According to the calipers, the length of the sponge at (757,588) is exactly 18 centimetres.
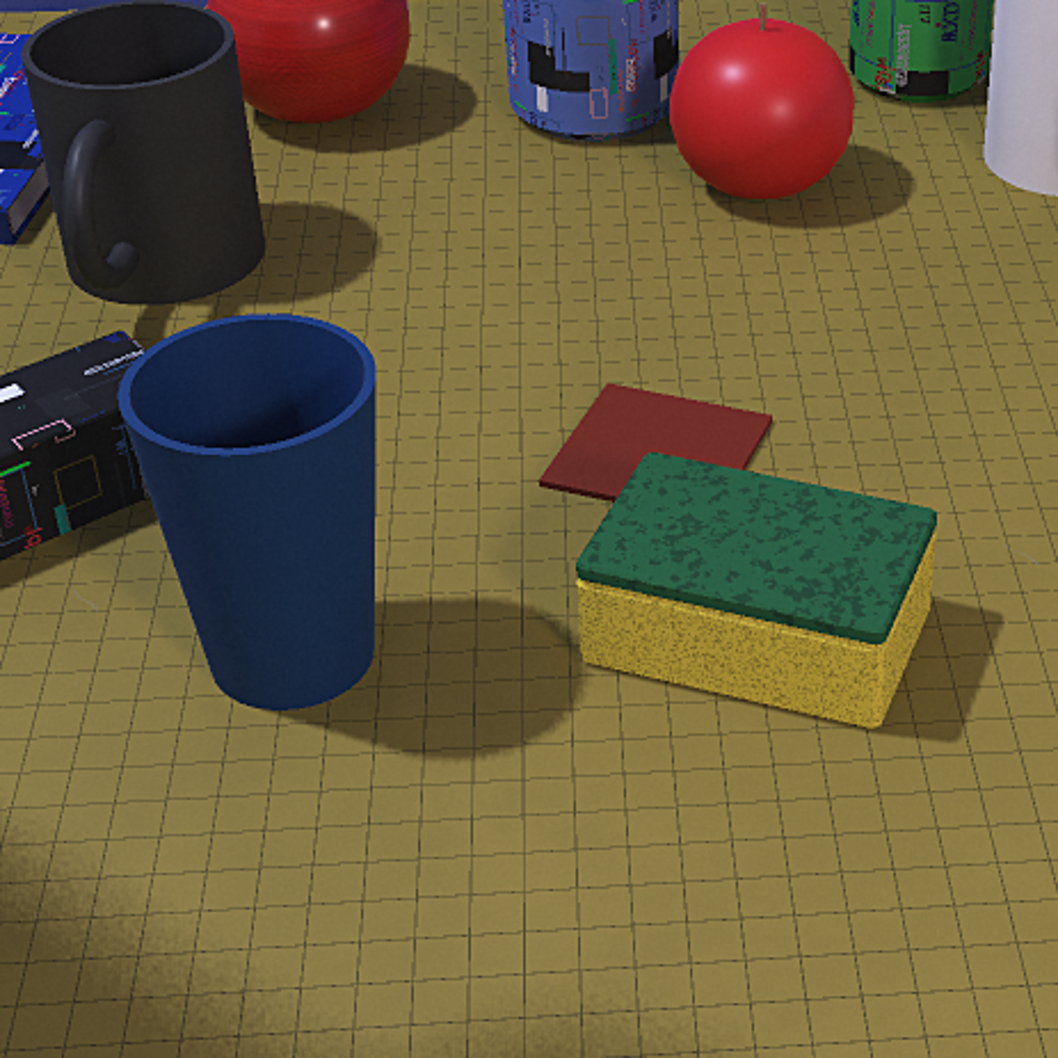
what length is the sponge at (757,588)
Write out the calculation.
True span = 18.0 cm, as given
So the length is 18.0 cm.
